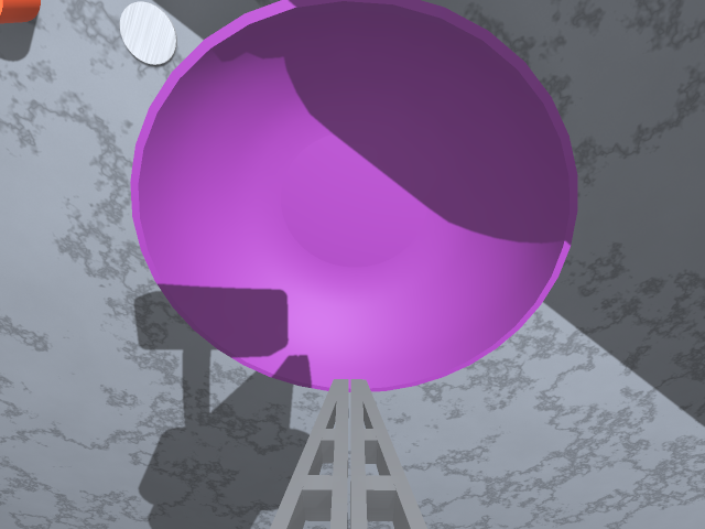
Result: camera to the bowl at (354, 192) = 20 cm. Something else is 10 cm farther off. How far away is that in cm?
30 cm.

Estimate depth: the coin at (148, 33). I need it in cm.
About 16.7 cm.

